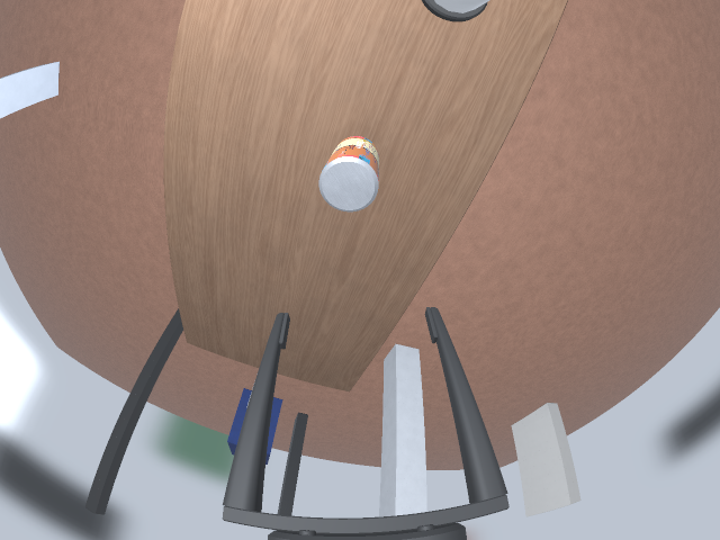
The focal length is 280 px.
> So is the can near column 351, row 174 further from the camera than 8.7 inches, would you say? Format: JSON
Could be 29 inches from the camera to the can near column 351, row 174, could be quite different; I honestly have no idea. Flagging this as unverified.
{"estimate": true}
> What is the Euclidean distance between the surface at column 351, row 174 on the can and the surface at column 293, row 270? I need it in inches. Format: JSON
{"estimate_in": 11.5}
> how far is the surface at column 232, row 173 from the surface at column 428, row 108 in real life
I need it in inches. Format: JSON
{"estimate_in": 12.6}
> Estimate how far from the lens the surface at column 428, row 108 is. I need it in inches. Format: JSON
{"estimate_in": 13.4}
